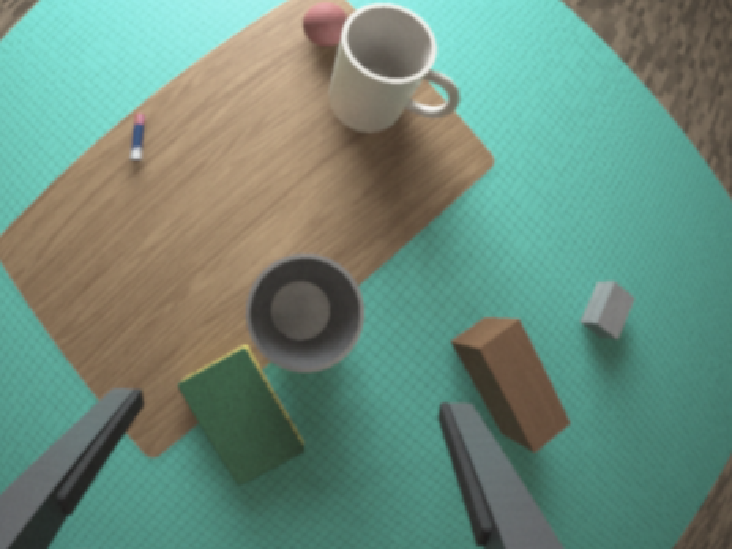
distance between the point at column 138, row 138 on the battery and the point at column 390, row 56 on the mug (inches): 9.2
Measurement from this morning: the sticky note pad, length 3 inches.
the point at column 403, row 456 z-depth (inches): 15.8
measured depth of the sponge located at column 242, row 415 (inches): 13.9
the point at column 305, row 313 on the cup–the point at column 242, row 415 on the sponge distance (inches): 3.9
